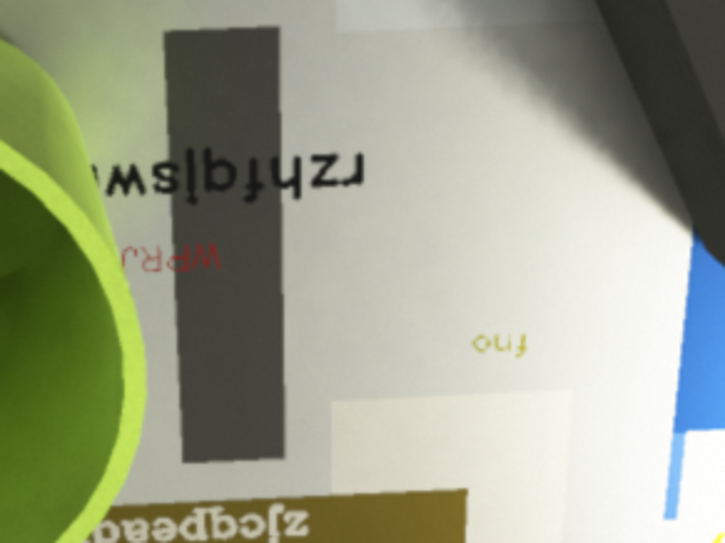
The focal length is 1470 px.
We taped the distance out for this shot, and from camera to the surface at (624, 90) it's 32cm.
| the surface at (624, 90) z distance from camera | 32cm. |
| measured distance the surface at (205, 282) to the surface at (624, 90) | 10cm. |
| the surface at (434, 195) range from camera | 32cm. |
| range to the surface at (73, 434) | 24cm. |
